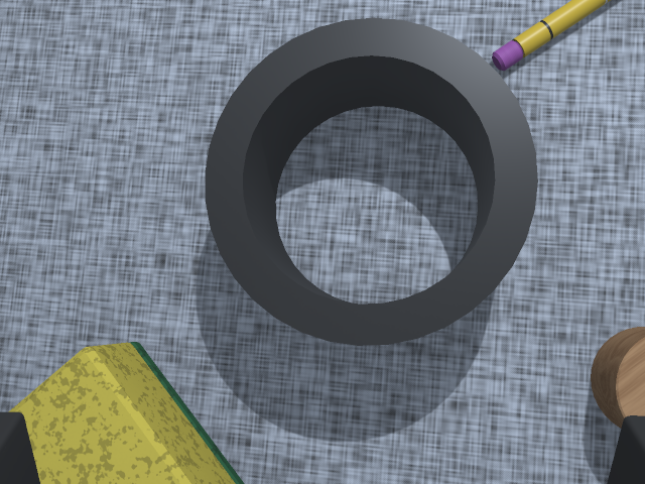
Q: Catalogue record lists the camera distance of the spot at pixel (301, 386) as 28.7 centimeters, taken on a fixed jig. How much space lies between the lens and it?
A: 28.7 centimeters
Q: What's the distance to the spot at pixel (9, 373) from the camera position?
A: around 30.7 centimeters
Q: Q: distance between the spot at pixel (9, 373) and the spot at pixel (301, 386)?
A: around 14.4 centimeters
